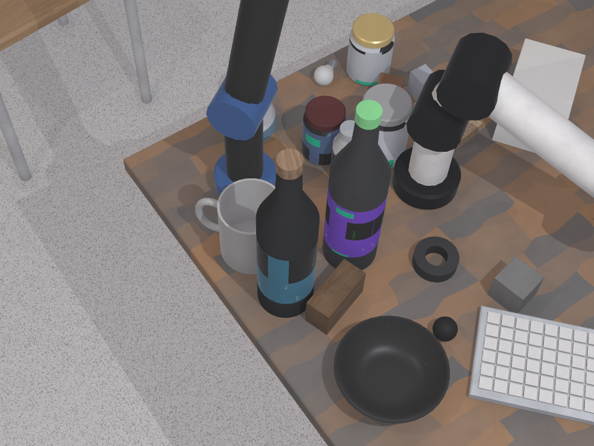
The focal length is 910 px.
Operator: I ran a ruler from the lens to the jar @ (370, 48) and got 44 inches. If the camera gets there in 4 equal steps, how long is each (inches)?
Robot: 11 inches
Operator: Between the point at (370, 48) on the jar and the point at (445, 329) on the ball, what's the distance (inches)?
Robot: 14.5 inches
